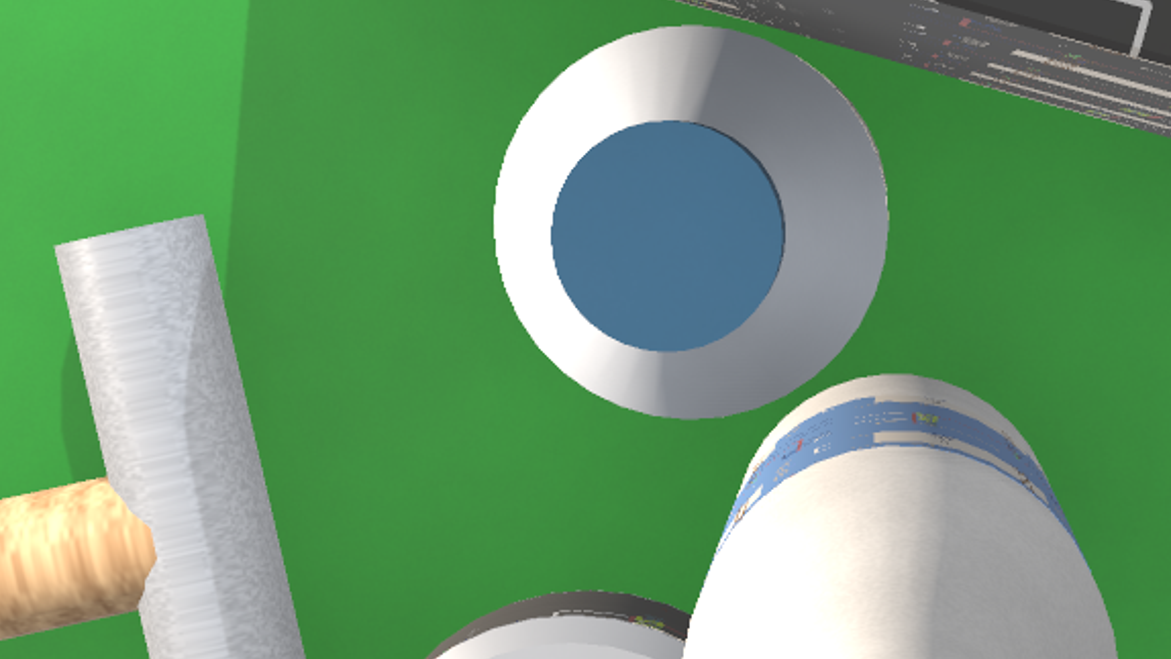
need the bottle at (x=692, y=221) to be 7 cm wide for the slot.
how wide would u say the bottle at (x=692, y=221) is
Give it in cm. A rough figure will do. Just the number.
6

